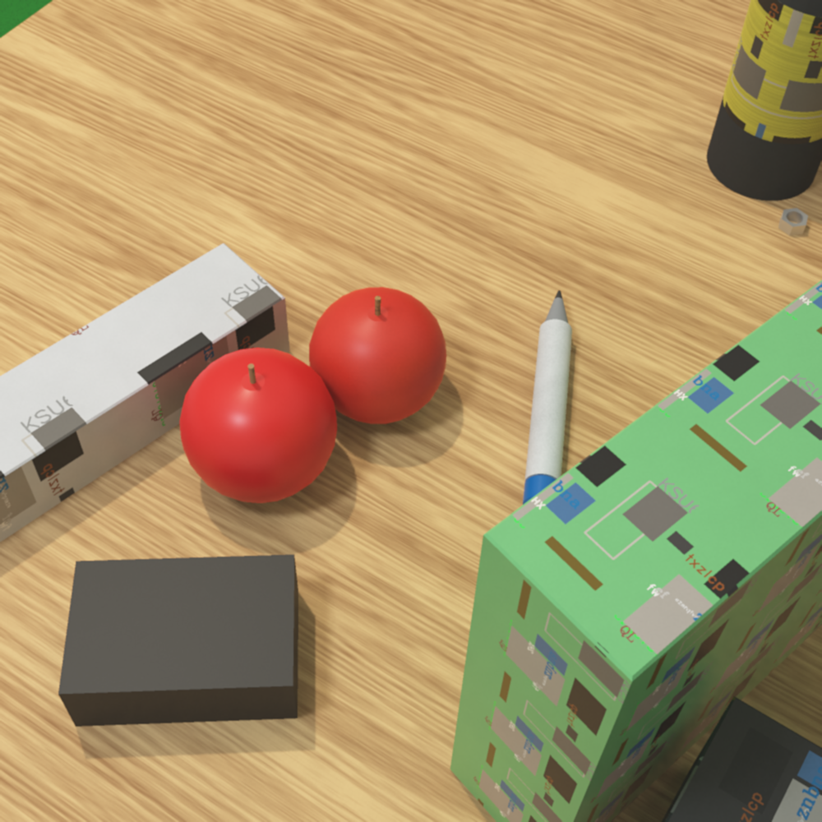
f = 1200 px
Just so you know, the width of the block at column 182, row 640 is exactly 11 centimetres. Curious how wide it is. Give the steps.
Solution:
True size = 11.0 cm (as stated)
There's nothing to calculate: the width is 11.0 cm.
